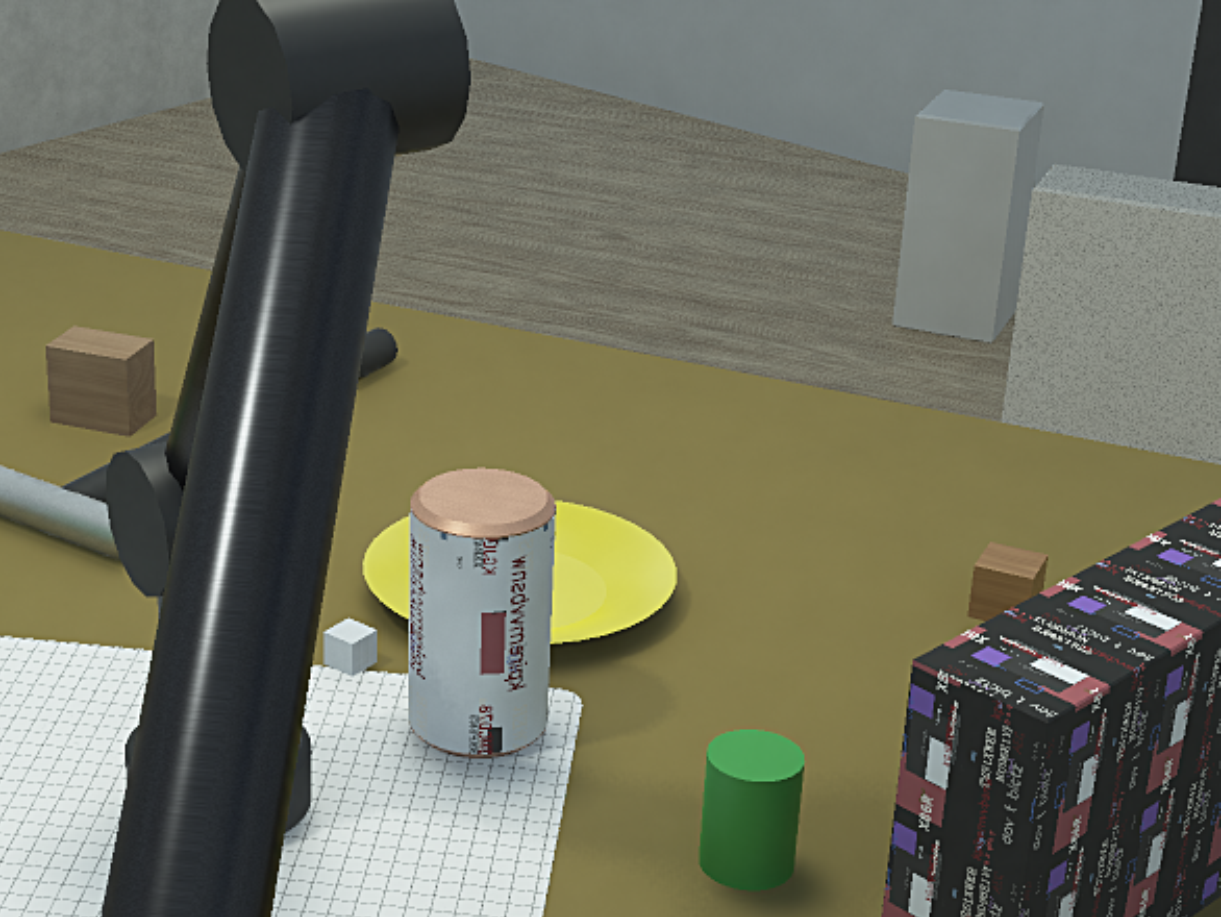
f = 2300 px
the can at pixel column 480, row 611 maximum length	133 millimeters
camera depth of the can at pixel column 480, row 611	1032 millimeters
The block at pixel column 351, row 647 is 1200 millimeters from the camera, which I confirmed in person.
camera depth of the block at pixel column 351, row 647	1200 millimeters
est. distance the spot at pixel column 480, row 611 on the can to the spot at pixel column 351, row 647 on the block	124 millimeters
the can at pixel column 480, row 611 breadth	68 millimeters
